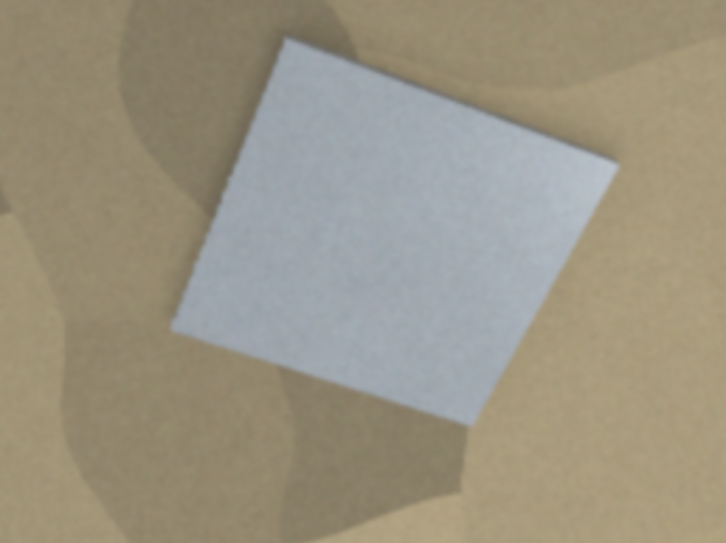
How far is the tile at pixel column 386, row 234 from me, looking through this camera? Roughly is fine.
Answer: 20 centimeters.
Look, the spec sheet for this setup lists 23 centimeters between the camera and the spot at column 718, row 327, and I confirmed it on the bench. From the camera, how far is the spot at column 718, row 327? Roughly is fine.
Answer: 23 centimeters.
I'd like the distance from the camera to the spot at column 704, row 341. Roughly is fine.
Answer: 23 centimeters.
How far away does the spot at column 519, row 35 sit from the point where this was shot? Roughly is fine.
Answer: 20 centimeters.
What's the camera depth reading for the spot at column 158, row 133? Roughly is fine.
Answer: 21 centimeters.
